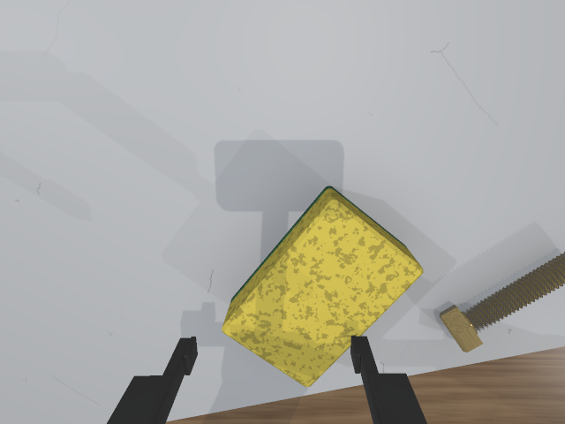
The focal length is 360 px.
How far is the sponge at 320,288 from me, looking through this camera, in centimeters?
19.5 centimeters.
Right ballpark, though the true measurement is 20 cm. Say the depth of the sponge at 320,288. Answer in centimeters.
20 centimeters.
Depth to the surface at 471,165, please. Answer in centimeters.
21.2 centimeters.
